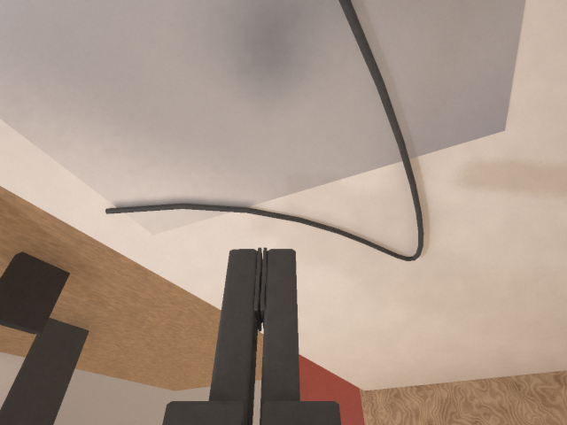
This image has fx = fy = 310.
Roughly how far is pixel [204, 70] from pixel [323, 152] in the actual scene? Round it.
~8 cm
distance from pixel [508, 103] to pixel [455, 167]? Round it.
~5 cm
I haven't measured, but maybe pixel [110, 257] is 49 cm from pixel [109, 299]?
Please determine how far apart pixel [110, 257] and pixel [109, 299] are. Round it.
~70 cm
